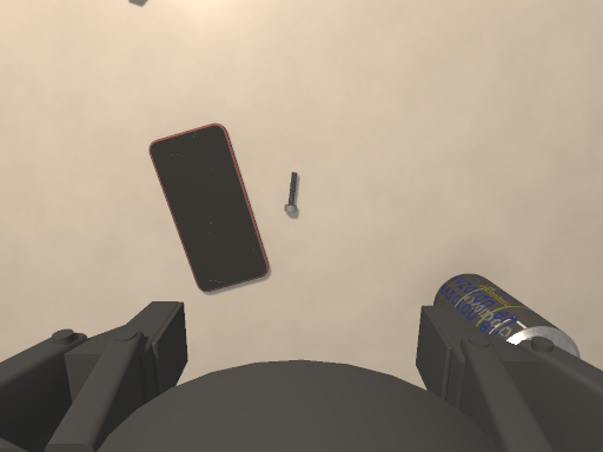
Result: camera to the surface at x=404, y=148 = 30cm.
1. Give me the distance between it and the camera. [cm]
30cm
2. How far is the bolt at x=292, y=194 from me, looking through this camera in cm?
29.8cm
